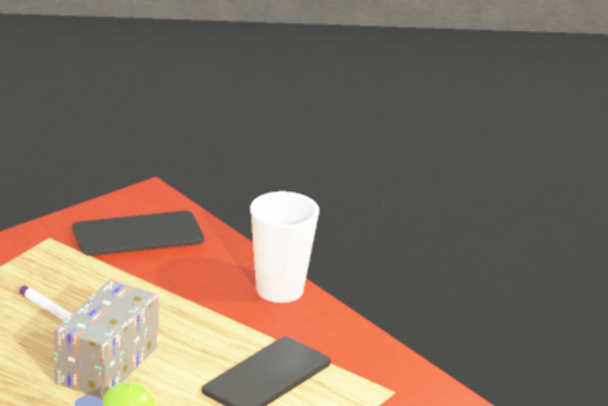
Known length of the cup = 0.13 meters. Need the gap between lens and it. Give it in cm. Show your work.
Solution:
Real size ≈ 13.0 cm (from the question)
Edges: (284, 193), (284, 301)
Apparent size = 301 - 193 = 108 px
Focal length ≈ 2520 px
Depth = focal length · real size / apparent size = 2520 · 13.0 / 108 = 303.3 cm
